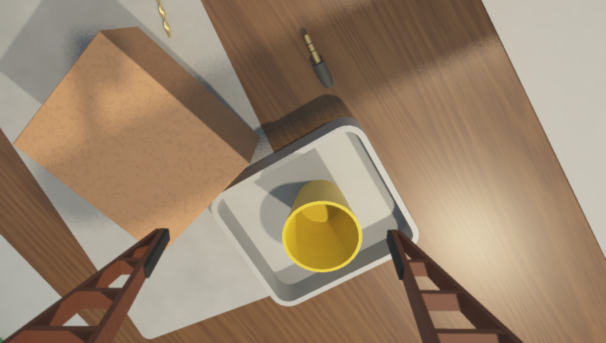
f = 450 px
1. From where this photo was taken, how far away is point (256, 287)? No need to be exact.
Around 0.53 m.
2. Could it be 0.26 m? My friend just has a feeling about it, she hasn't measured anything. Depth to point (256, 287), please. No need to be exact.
Around 0.53 m.
